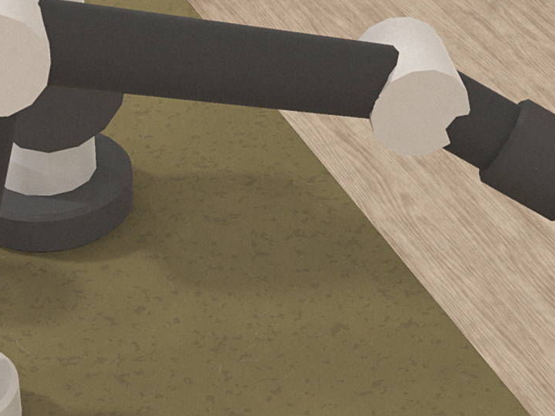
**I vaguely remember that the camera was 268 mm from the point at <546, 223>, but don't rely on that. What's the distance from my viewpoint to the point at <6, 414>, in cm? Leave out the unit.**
100.3

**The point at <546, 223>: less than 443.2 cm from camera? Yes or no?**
yes

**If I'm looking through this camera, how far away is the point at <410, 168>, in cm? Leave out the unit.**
297.9

